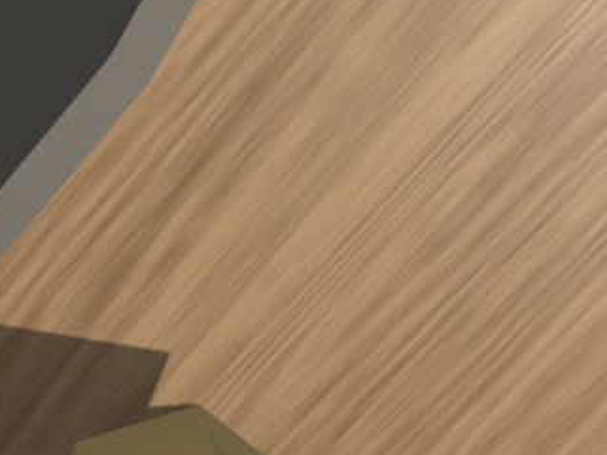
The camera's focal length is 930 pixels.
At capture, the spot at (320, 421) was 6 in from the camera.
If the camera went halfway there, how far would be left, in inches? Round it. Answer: 3
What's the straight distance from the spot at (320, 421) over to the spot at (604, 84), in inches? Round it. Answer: 3
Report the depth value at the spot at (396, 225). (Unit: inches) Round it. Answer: 6
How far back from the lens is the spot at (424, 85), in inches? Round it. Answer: 5
